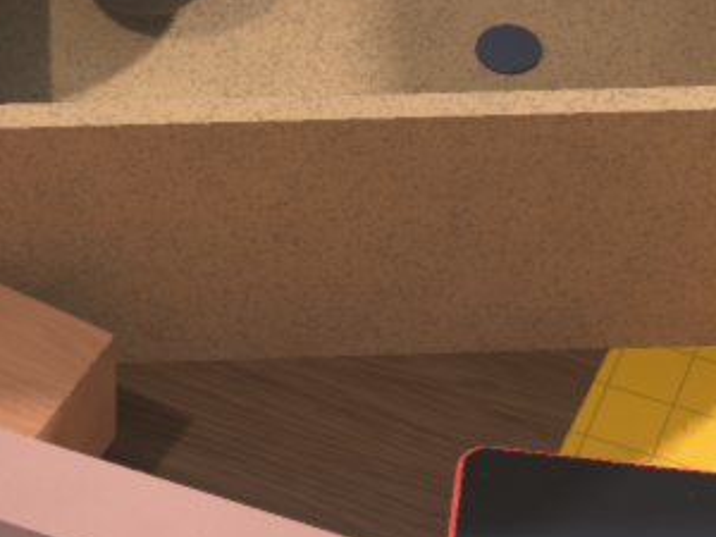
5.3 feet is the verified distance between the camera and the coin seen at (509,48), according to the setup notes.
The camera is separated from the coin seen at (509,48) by 5.3 feet.
